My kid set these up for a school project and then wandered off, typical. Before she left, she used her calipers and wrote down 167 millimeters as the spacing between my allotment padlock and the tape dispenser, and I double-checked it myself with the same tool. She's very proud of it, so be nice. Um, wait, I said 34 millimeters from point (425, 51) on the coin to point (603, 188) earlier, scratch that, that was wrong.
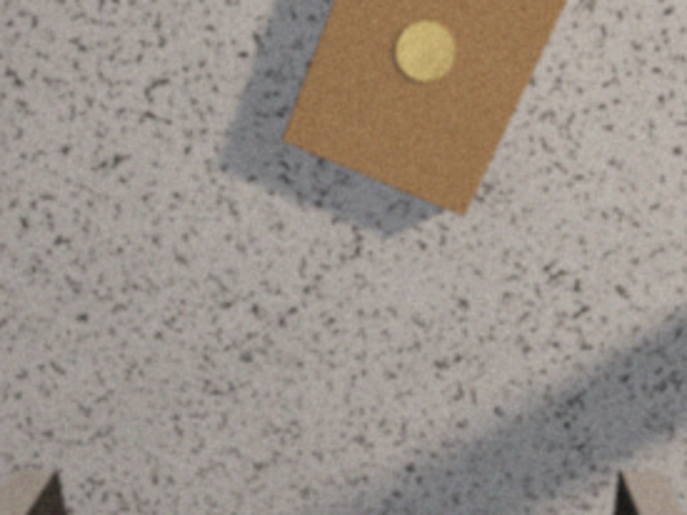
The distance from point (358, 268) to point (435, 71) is 107 millimeters.
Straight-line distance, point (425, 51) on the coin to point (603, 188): 110 millimeters.
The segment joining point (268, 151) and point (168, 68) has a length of 56 millimeters.
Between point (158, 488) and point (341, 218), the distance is 185 millimeters.
